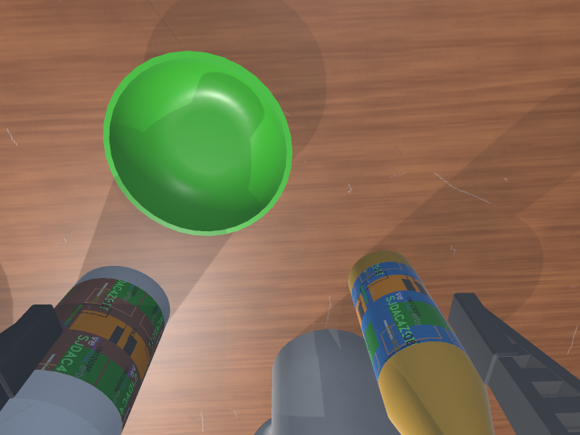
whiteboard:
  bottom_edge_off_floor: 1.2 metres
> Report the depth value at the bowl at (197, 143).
Around 0.209 metres
